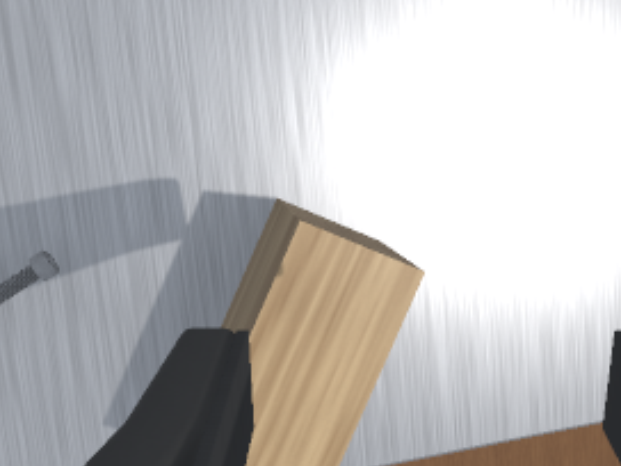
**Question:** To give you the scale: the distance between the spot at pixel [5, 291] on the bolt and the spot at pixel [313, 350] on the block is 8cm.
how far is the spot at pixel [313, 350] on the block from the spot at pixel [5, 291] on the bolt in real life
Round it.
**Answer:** 8cm

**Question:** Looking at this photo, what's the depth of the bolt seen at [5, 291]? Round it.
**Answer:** 19cm

